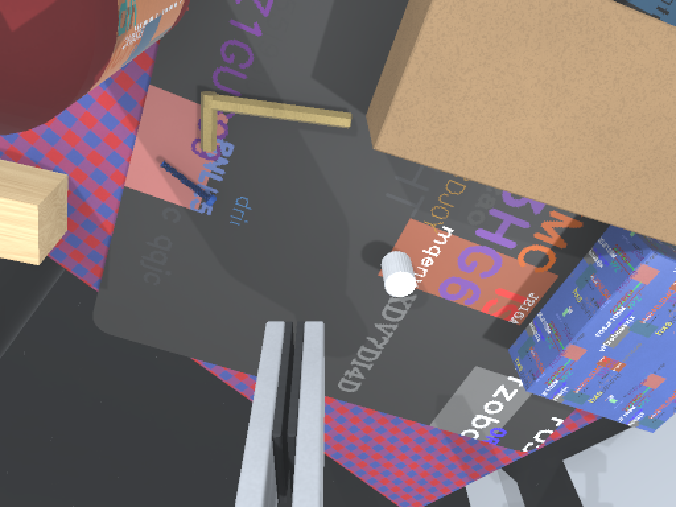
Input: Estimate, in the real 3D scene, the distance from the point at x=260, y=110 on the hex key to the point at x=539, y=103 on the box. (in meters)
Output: 0.12
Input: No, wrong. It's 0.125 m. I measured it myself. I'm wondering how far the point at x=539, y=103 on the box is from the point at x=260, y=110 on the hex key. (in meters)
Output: 0.125
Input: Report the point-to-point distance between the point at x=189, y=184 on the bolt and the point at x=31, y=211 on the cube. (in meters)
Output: 0.074
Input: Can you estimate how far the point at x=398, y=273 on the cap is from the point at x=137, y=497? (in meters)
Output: 1.738
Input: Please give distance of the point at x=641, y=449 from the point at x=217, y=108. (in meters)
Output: 1.685
